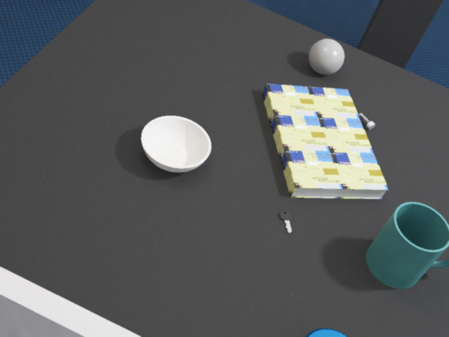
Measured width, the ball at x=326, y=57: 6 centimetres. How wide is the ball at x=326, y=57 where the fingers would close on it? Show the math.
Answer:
Real span = 6.0 cm (from the question)
There's nothing to calculate: the width is 6.0 cm.
